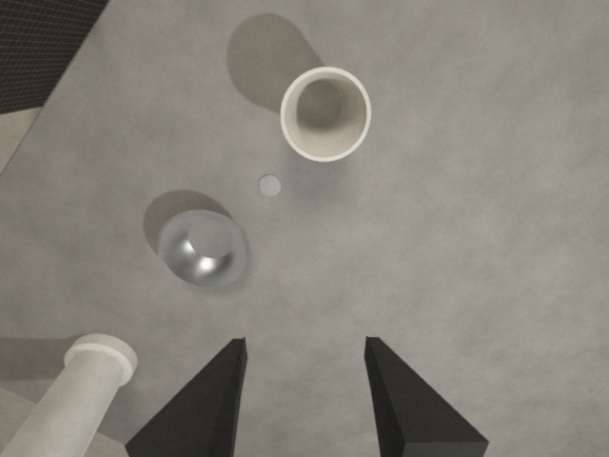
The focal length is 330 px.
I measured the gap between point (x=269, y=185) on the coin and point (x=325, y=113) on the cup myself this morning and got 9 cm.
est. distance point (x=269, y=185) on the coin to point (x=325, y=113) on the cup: 9 cm.
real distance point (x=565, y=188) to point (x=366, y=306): 25 cm.
